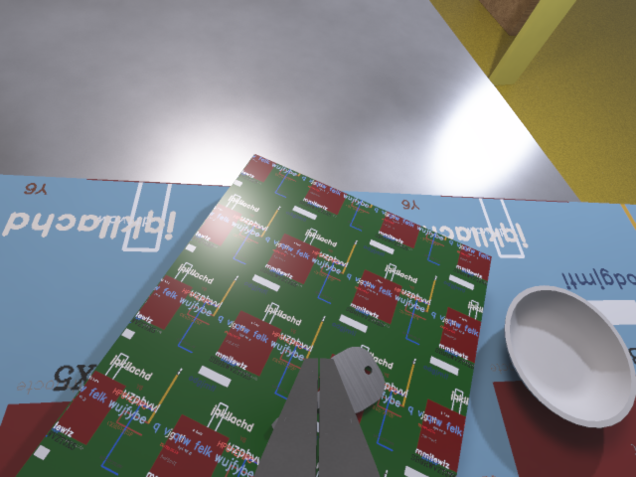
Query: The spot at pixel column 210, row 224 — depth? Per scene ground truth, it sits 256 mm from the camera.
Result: Depth: 256 mm.
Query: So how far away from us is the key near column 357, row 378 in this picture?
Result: The depth is 214 mm.
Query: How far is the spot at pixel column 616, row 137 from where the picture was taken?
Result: 2213 mm from the camera.
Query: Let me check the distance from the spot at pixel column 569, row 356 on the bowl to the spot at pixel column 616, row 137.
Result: 2735 mm
